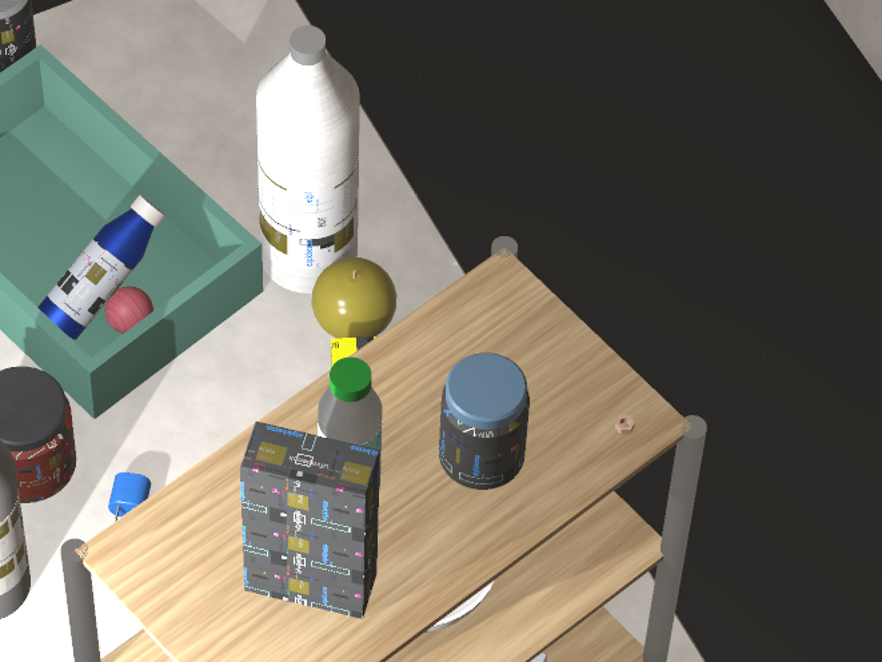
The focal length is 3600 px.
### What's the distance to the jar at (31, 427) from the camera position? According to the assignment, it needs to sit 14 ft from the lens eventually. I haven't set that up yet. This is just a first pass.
Estimated at 10 ft.

